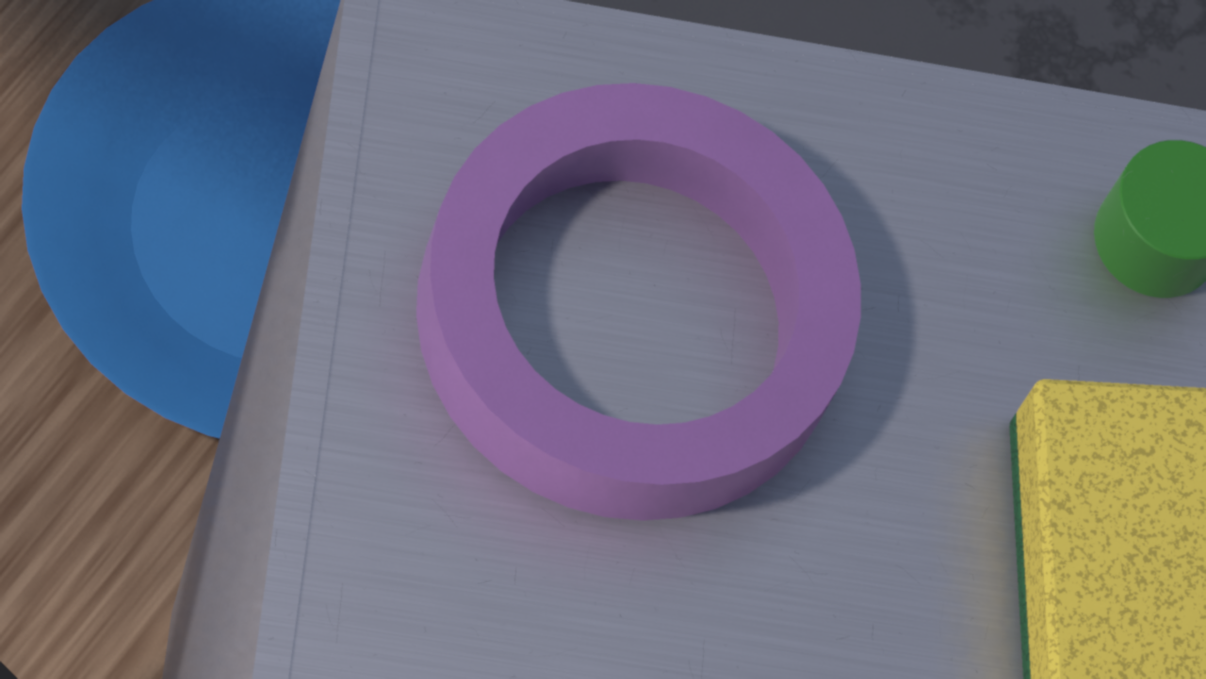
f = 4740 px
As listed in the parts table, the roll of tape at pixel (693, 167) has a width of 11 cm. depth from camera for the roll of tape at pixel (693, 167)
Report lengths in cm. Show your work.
Actual span = 11.0 cm (as stated)
Opposite edges: (438, 214), (837, 390)
Apparent span = √((837 - 438)² + (390 - 214)²) = 436 px
Distance from the camera = focal length · actual span / apparent span = 4740 · 11.0 / 436 = 119.6 cm
